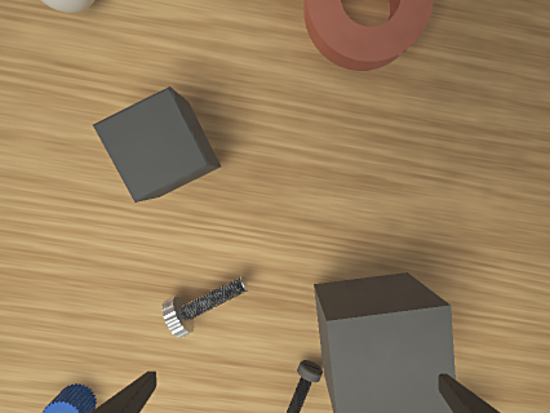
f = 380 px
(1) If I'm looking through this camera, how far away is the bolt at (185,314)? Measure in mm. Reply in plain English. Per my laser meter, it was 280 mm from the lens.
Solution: That's 280 mm.
